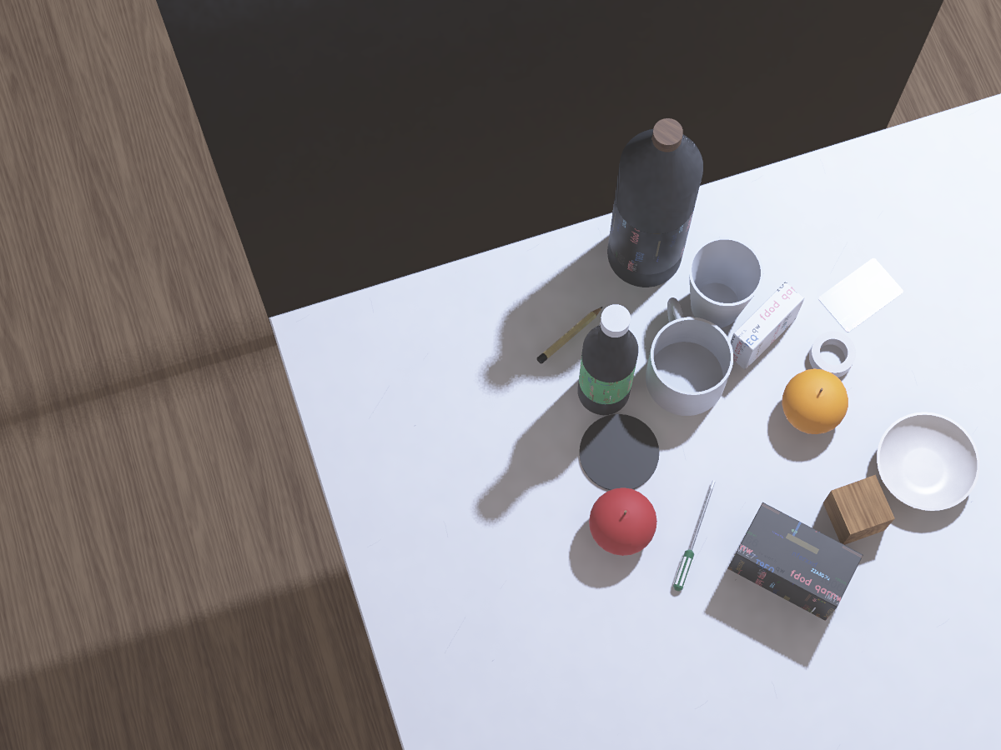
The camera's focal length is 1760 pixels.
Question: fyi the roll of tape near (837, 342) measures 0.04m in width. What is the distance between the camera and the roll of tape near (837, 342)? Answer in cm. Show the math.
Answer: Physical span = 4.0 cm (your figure)
Edges: (812, 345), (854, 360)
Span in pixels = sqrt((854 - 812)^2 + (360 - 345)^2) = 45 px
Depth = focal length * physical span / span in pixels = 1760 * 4.0 / 45 = 156.4 cm
